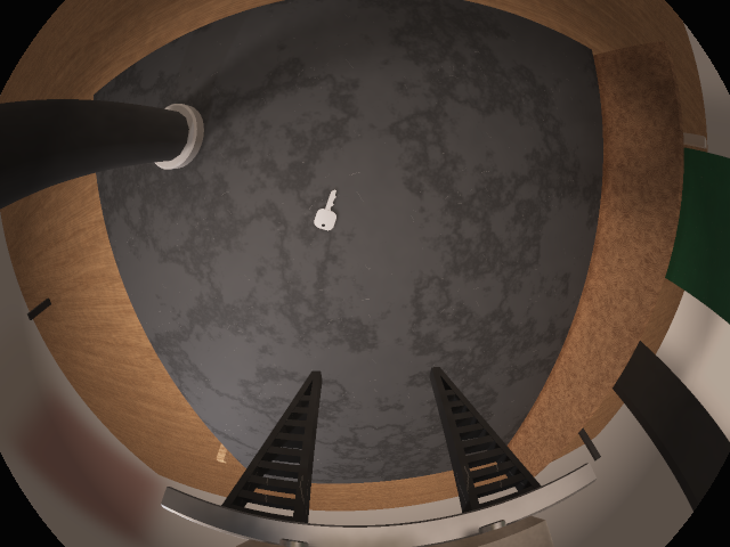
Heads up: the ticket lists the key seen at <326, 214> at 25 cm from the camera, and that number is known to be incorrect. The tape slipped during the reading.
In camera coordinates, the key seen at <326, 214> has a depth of 30 cm.
